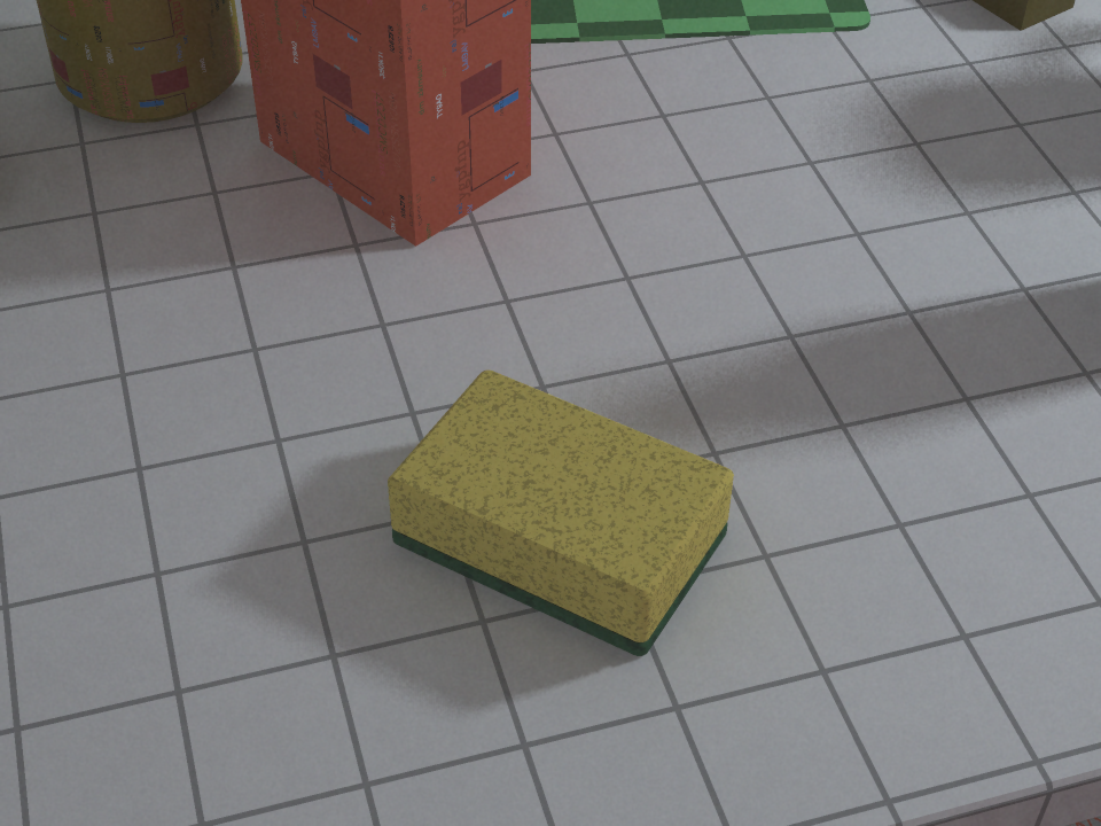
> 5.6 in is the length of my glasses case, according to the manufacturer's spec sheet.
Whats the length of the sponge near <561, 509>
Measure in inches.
Approximately 3.9 in.
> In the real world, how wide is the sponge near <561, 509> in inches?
Just about 2.6 in.
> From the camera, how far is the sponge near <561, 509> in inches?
Looks like 20.7 in.
